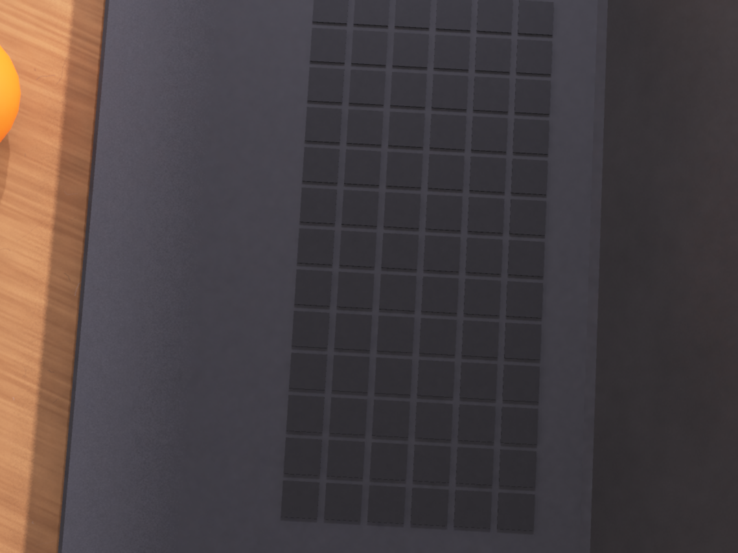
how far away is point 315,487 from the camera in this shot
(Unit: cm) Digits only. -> 85.3
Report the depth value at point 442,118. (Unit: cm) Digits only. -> 88.7
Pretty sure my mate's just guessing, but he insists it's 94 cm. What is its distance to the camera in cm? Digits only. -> 88.7
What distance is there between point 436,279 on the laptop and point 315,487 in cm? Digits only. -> 10.8
